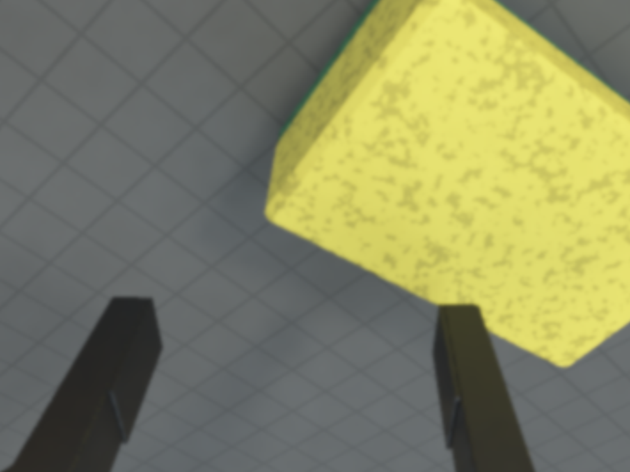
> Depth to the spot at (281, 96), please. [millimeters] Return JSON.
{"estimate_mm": 145}
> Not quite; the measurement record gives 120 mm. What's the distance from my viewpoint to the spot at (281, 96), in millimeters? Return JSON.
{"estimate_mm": 120}
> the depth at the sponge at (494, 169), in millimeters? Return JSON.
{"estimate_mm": 94}
